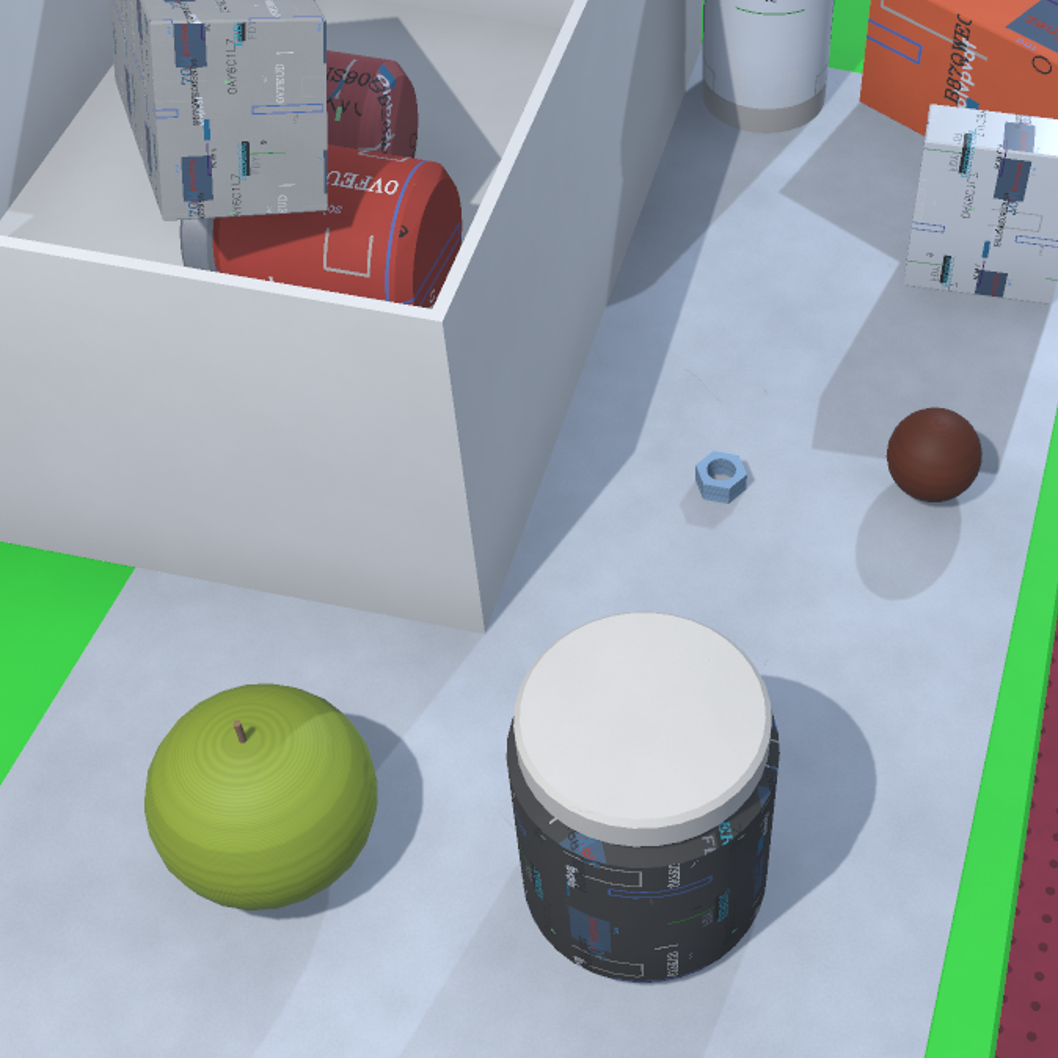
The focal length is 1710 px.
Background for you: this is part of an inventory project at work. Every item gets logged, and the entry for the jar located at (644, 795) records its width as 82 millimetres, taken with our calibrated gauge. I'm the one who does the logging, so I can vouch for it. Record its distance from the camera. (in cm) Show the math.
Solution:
True size ≈ 8.2 cm, as given
Edges: (512, 797), (774, 797)
Apparent size = 774 - 512 = 262 px
Depth = focal length · true size / apparent size = 1710 · 8.2 / 262 = 53.5 cm
